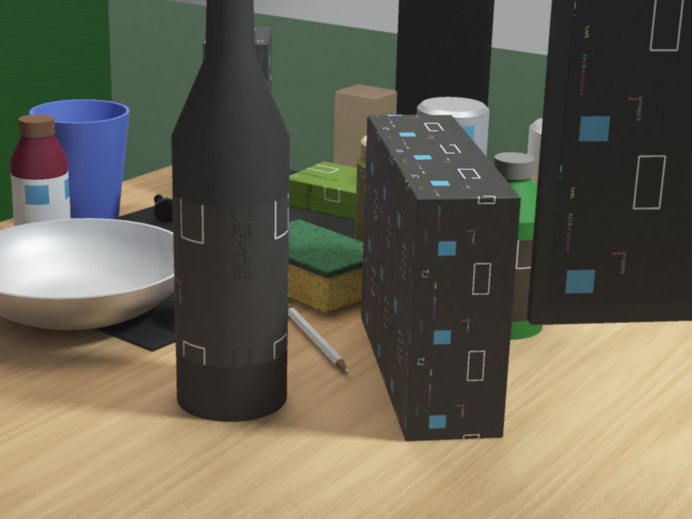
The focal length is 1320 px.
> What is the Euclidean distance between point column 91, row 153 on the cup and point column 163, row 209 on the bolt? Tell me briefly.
Roughly 9 centimetres in a straight line.
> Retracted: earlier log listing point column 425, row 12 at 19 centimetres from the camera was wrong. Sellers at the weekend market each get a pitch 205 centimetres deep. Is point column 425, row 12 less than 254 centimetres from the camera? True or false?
False.
